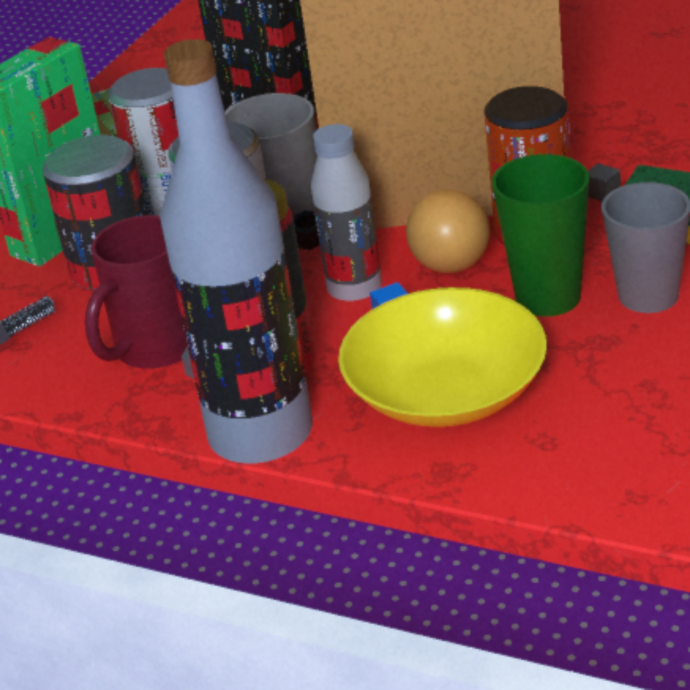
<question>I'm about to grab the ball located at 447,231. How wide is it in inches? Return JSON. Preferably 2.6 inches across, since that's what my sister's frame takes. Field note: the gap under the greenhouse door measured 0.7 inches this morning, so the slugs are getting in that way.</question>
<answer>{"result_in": 2.5}</answer>
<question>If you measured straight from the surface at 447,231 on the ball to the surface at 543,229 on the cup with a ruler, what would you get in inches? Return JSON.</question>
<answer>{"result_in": 3.9}</answer>
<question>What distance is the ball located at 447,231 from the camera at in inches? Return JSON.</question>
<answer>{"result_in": 47.8}</answer>
